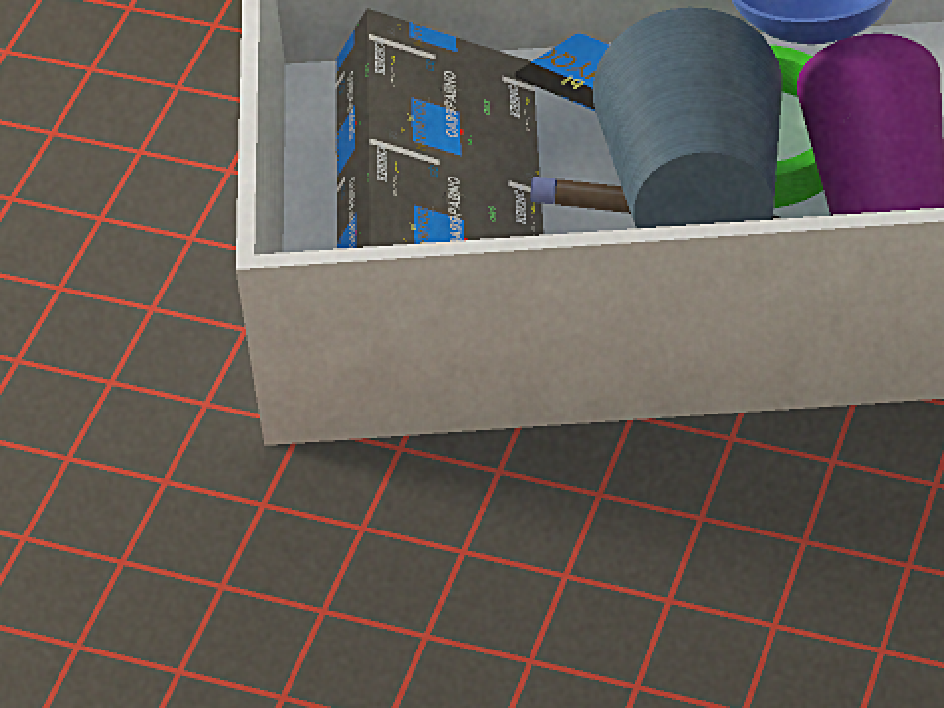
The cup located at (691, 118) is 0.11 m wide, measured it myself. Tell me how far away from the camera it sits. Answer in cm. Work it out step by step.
Real span = 11.0 cm (as stated)
Endpoints: (597, 118), (780, 118)
Span in the image = 780 - 597 = 183 px
Focal length ~ 3420 px
Distance = focal length * real span / span in the image = 3420 * 11.0 / 183 = 205.6 cm
